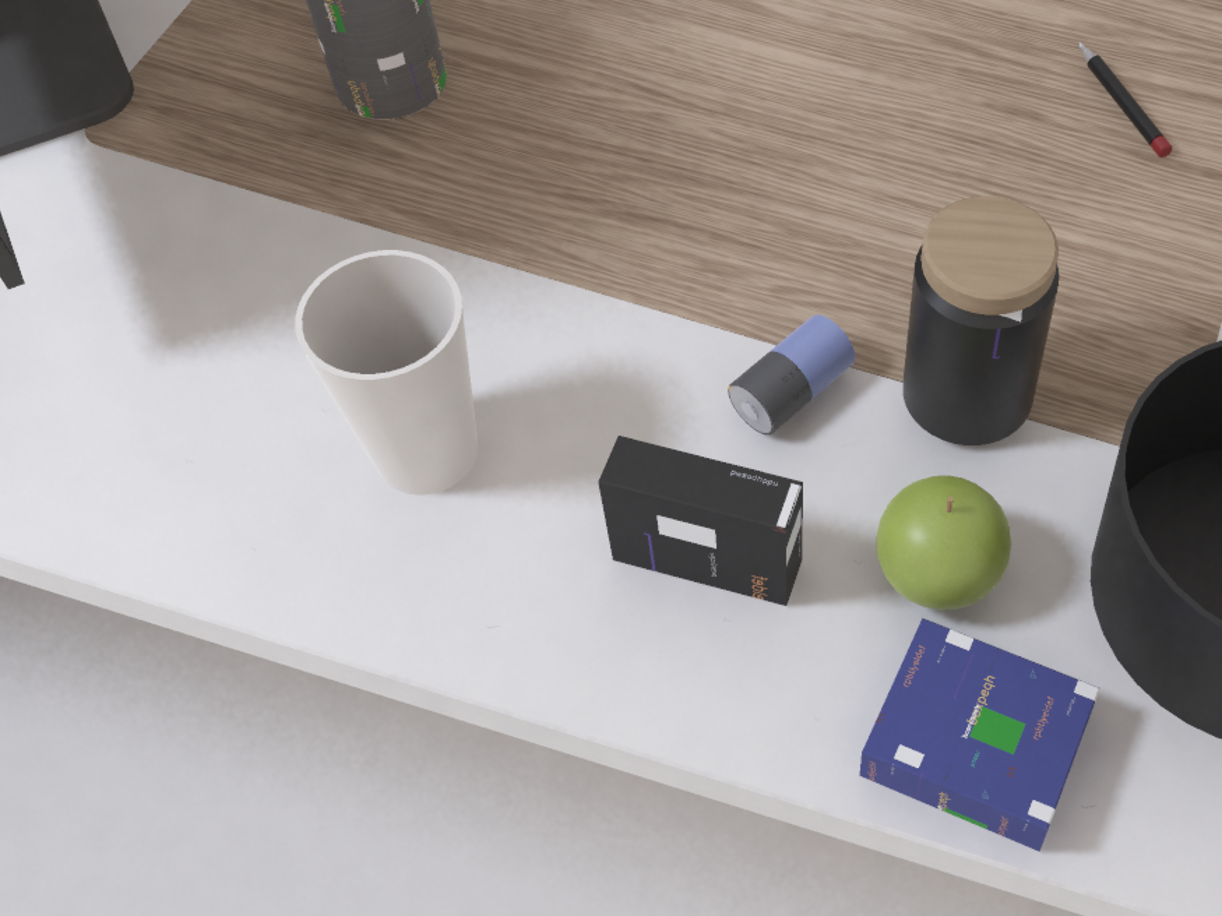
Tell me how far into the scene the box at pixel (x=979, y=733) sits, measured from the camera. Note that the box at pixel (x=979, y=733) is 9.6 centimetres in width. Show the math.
Actual span = 9.6 cm (your figure)
Edge pixels: (887, 697), (1068, 769)
Span in pixels = √((1068 - 887)² + (769 - 697)²) = 195 px
Focal length ≈ 1590 px
Depth = focal length · actual span / span in pixels = 1590 · 9.6 / 195 = 78.3 cm
